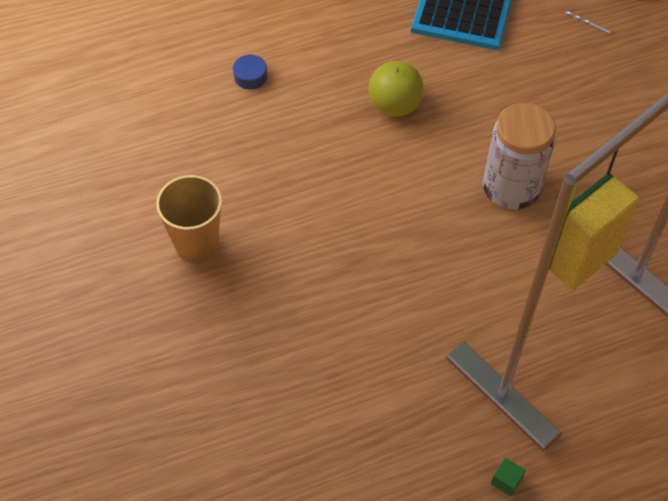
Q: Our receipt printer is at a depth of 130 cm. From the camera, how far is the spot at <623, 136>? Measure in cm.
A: 98.7
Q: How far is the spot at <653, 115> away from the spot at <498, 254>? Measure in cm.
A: 48.1
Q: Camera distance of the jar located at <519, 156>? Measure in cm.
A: 139.4
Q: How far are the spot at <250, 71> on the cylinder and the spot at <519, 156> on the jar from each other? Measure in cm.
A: 41.6
